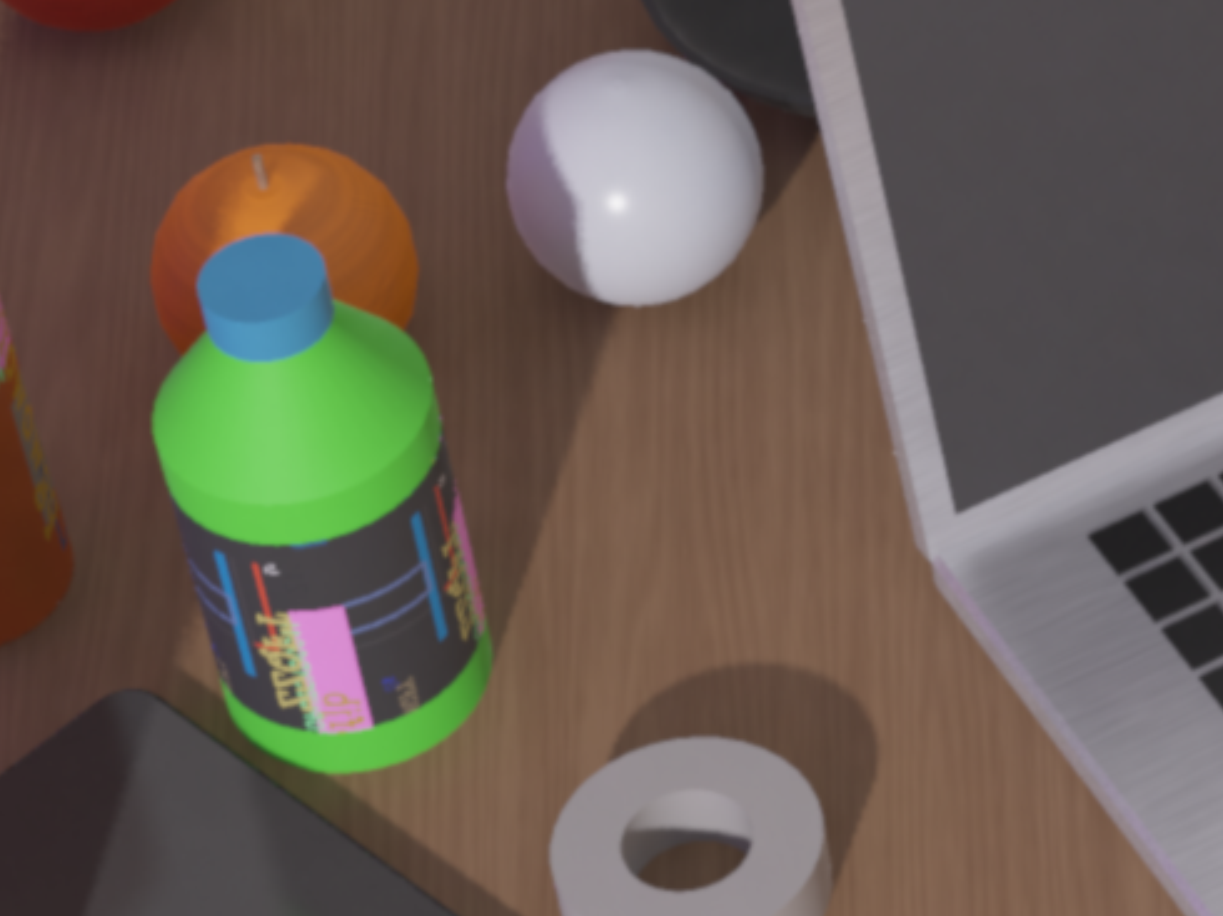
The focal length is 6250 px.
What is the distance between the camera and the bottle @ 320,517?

It's about 1.48 m away.

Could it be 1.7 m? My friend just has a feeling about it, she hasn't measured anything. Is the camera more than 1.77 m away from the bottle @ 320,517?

No

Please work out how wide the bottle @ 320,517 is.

Around 0.07 m, I'd say.

